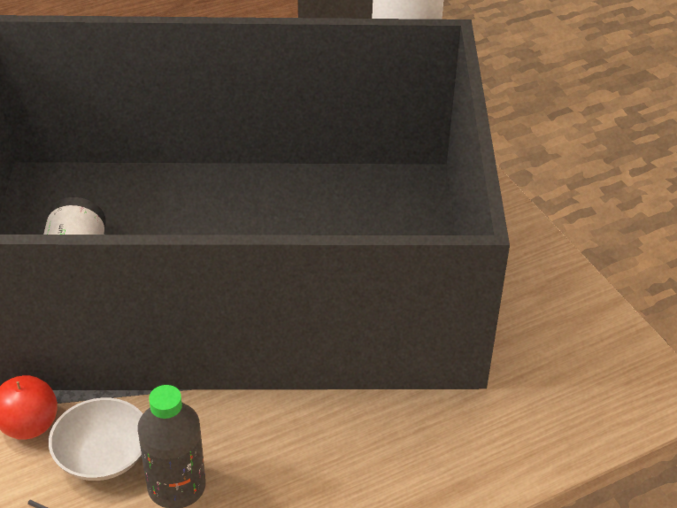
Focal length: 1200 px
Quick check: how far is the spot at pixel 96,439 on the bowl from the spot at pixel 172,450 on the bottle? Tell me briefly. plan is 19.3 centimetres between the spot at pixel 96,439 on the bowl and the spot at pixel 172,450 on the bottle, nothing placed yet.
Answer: They're about 15.6 centimetres apart.
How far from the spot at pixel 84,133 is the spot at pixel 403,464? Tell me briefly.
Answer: 62.6 centimetres or so.
